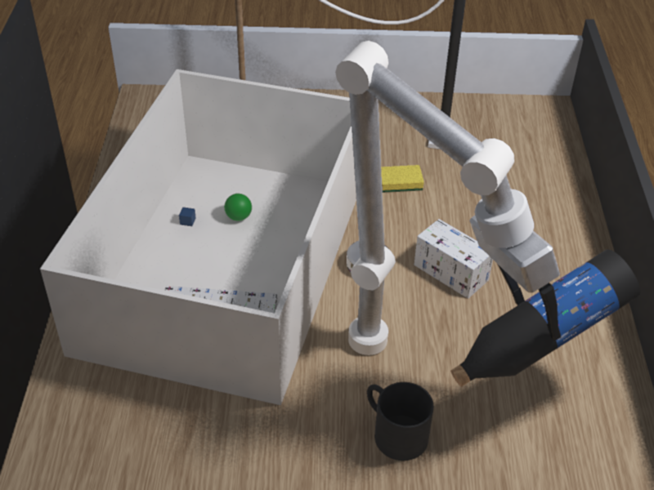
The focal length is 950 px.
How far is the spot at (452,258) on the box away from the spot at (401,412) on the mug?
1.1 feet
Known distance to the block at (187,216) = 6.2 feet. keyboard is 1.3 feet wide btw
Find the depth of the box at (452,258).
5.7 feet
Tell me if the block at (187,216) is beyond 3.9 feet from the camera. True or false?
true
